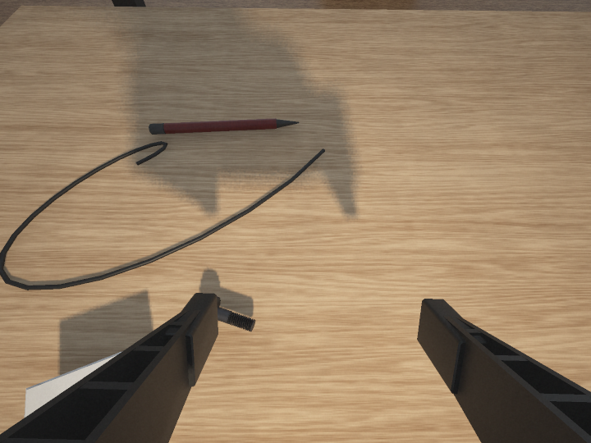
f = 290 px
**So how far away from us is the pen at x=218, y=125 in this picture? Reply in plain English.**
Around 272 millimetres.

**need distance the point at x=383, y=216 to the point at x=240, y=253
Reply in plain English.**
~117 millimetres

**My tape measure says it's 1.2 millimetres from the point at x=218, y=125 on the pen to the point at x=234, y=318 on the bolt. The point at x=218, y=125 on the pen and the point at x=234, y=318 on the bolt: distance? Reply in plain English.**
About 181 millimetres, going by the photo. Is 1.2 millimetres a typo?

